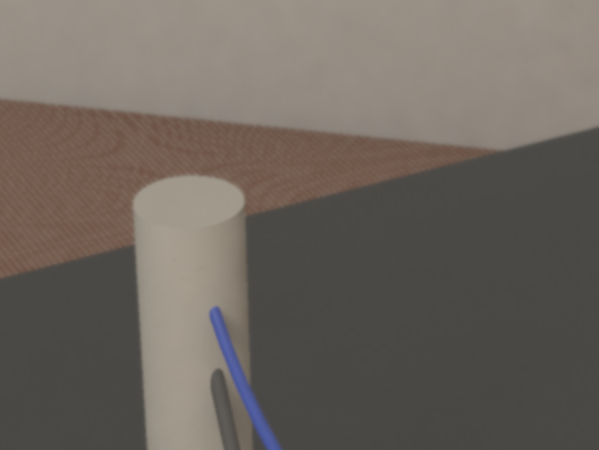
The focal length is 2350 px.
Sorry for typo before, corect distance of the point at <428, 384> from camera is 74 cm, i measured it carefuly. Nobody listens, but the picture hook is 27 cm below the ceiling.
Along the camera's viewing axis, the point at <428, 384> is 74 cm out.
